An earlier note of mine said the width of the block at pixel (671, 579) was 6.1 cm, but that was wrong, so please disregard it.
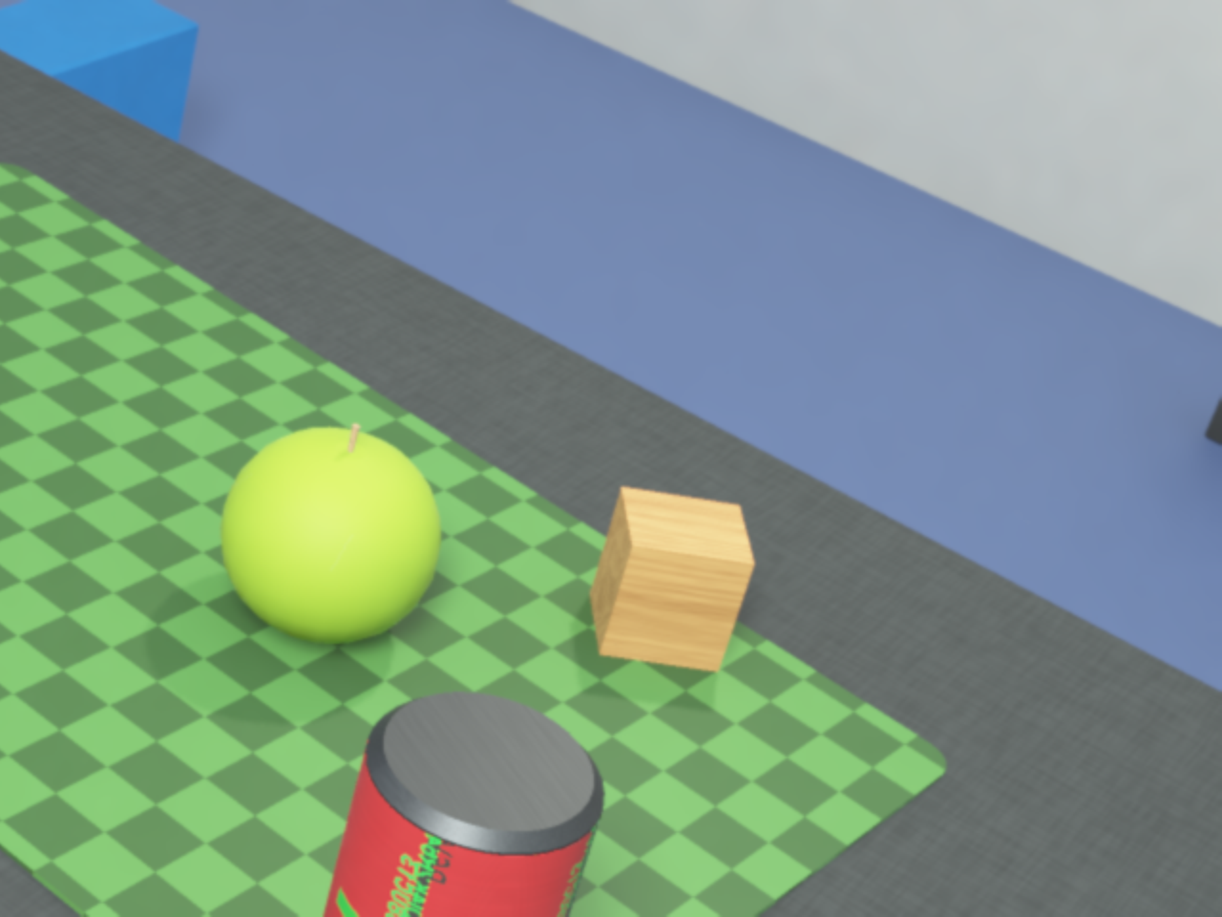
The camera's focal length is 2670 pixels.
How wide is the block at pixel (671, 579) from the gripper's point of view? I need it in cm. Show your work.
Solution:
Distance ≈ 98.1 cm
Endpoints: (598, 568), (743, 591)
Size in pixels = √((743 - 598)² + (591 - 568)²) = 147 px
Actual size = distance × size in pixels / focal length = 98.1 × 147 / 2670 = 5.4 cm
